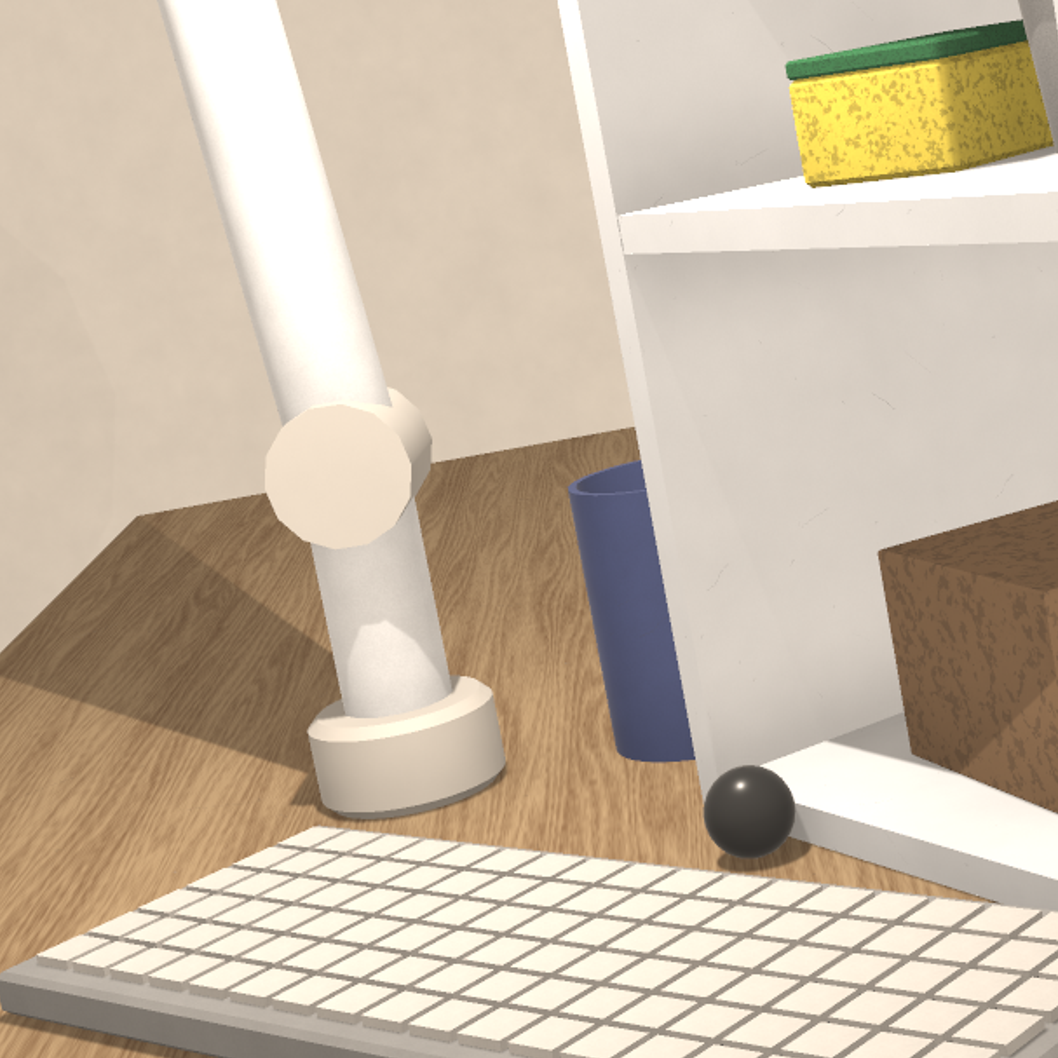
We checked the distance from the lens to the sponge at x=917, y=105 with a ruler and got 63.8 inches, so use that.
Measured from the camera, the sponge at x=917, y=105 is 63.8 inches away.
